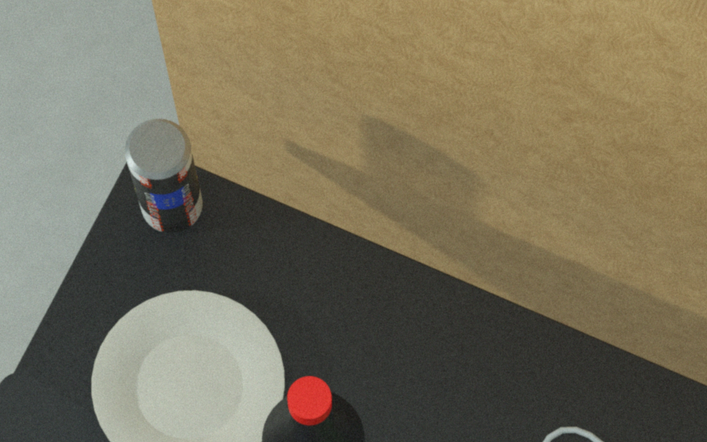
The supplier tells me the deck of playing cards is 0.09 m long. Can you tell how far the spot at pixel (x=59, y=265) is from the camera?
about 2.45 m
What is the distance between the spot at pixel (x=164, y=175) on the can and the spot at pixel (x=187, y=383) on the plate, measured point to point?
about 0.19 m
